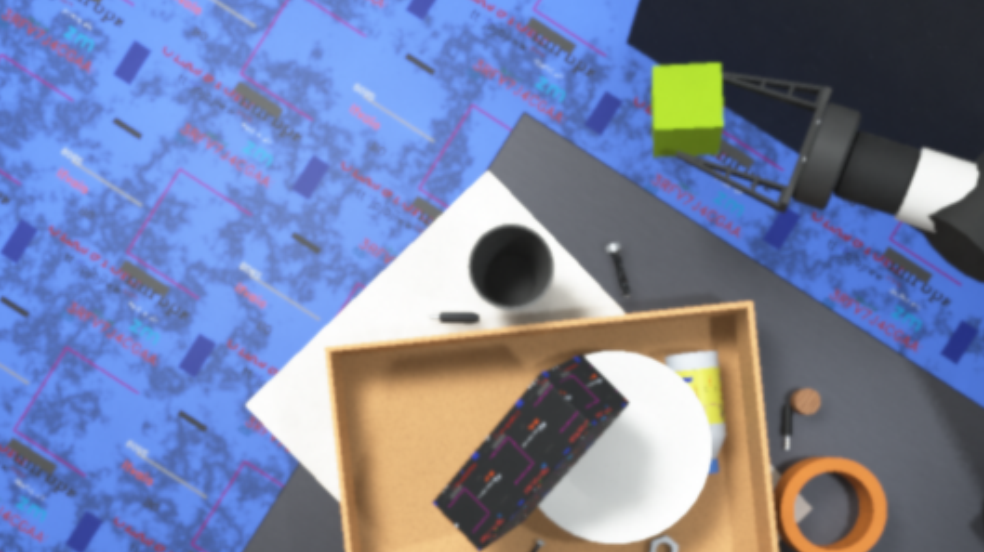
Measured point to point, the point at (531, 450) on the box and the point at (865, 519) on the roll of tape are 36.5 centimeters apart.
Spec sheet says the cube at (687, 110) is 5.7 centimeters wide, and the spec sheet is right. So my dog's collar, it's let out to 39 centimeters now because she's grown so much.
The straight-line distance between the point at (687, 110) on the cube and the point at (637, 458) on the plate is 34 centimeters.
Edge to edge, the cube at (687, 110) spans 5.7 centimeters.
